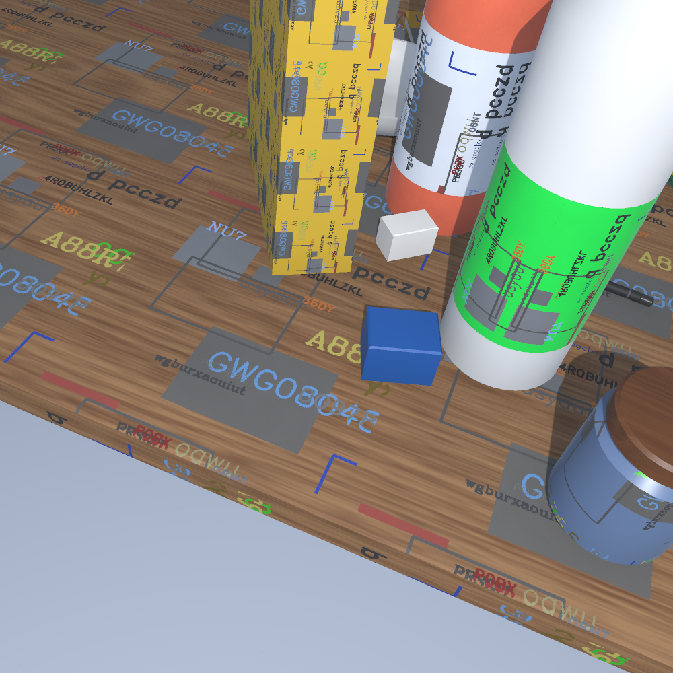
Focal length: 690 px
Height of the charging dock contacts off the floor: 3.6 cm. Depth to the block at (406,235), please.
51.7 cm
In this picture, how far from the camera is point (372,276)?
52 cm
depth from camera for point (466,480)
41.3 cm
